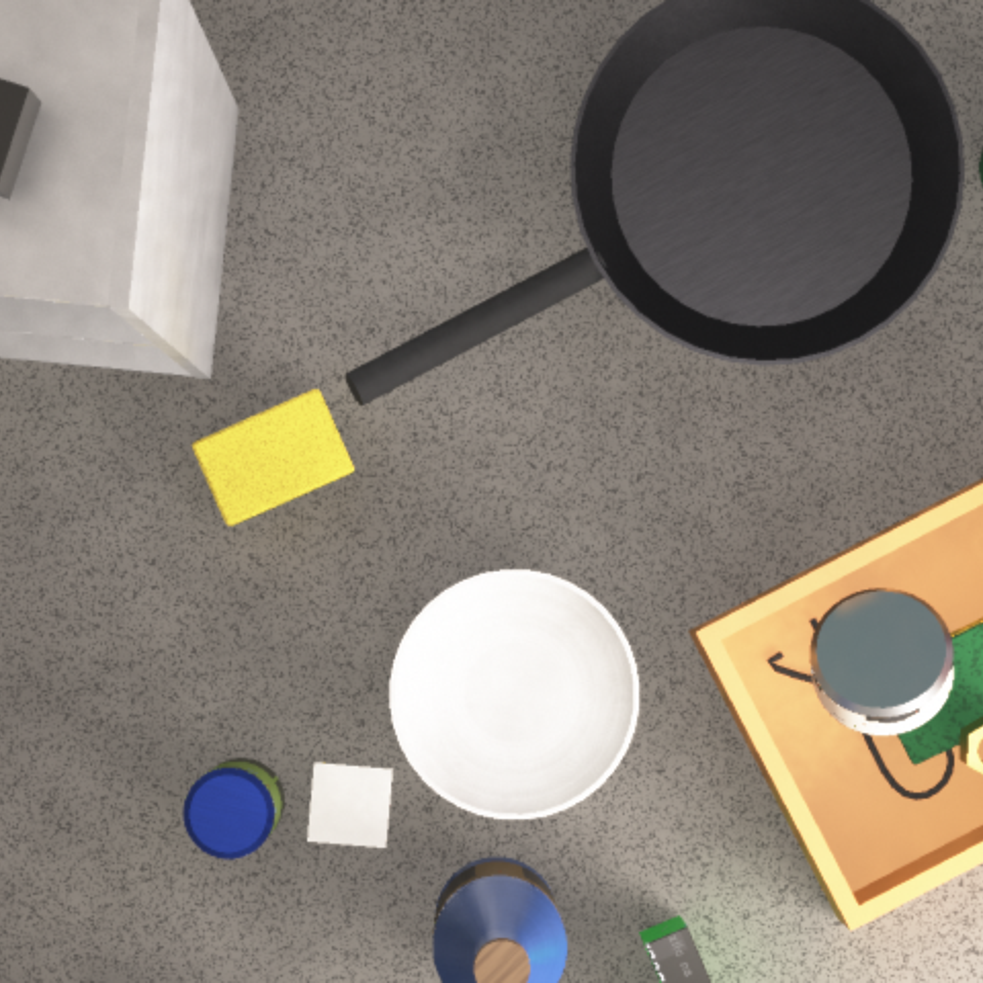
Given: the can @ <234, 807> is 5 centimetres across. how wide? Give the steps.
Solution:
Real size ≈ 5.0 cm, as given
No estimate is needed, so the answer is 5.0 cm.
